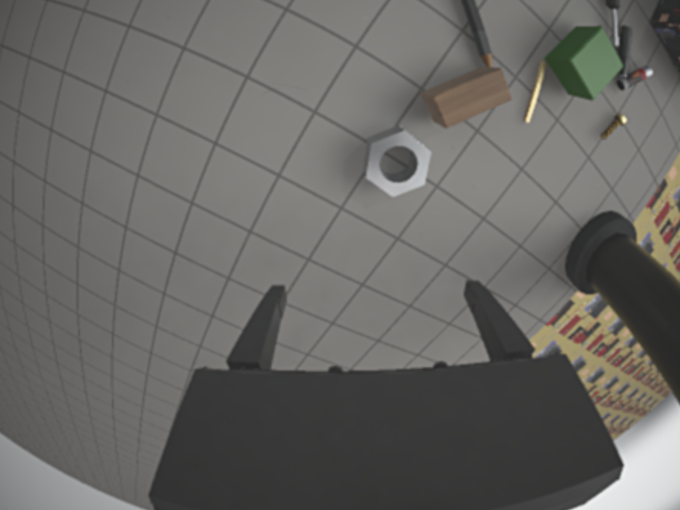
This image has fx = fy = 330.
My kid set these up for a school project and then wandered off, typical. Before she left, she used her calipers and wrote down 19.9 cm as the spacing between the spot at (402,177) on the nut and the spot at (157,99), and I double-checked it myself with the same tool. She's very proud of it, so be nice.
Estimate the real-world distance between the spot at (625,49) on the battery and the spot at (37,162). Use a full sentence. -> Measured in 3D, the distance from the spot at (625,49) on the battery to the spot at (37,162) is 55.7 cm.
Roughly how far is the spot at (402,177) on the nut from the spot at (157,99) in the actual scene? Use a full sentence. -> The segment joining the spot at (402,177) on the nut and the spot at (157,99) has a length of 19.9 cm.
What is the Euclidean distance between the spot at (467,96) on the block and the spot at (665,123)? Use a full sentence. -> As the crow flies, the spot at (467,96) on the block to the spot at (665,123) is 27 cm.
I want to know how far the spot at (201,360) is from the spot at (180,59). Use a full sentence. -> The segment joining the spot at (201,360) and the spot at (180,59) has a length of 31.8 cm.
